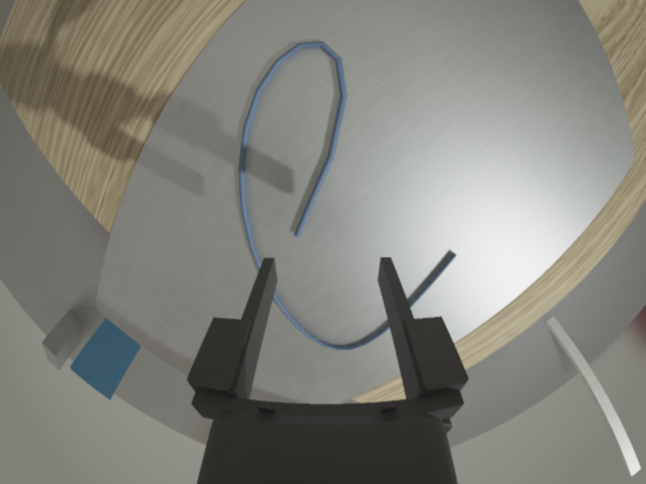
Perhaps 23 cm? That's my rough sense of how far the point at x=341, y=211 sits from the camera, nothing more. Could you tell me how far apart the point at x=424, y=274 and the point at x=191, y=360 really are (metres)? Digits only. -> 0.294
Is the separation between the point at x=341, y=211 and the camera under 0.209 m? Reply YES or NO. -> YES
